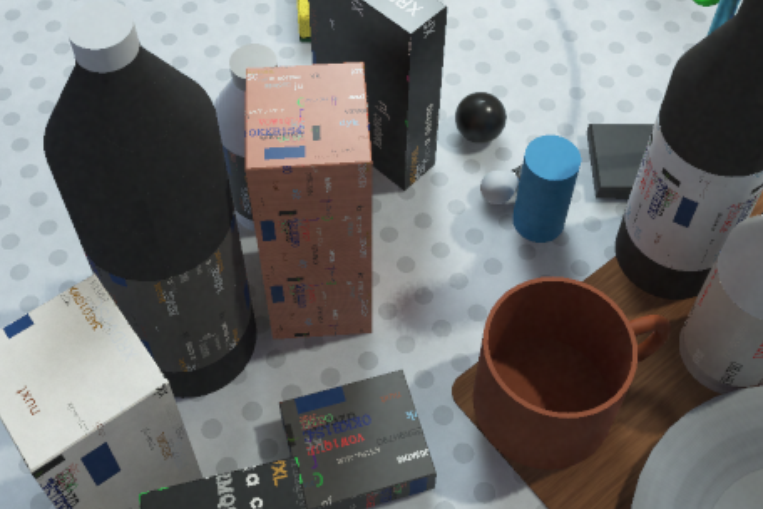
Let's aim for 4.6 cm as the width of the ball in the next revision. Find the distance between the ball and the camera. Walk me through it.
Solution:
True size ≈ 3.8 cm
Edge pixels: (455, 118), (506, 118)
Apparent size = 506 - 455 = 51 px
Focal length ≈ 1070 px
Depth = focal length * true size / apparent size = 1070 * 3.8 / 51 = 79.7 cm
